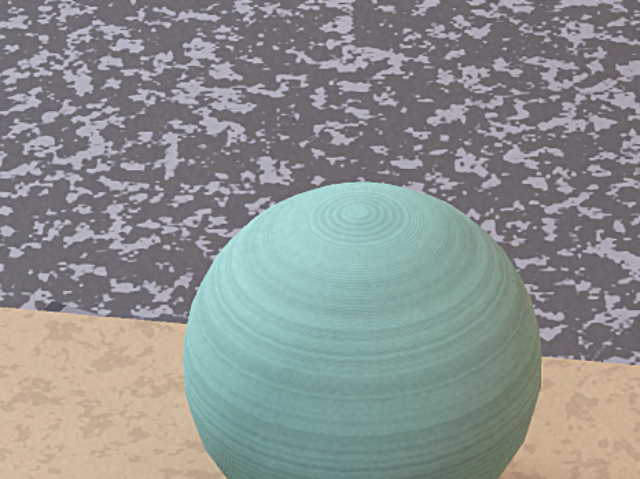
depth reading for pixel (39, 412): 49.5 centimetres
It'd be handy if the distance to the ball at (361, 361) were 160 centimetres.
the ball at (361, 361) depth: 43.1 centimetres
